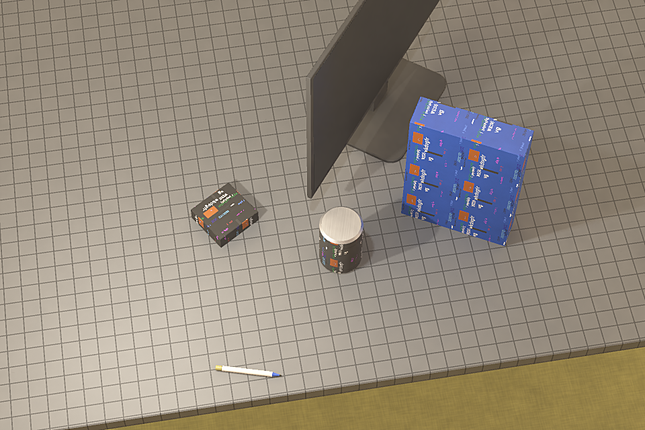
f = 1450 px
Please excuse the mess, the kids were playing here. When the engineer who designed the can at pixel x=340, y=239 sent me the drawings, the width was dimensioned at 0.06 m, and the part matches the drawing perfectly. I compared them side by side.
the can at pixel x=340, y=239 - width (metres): 0.06
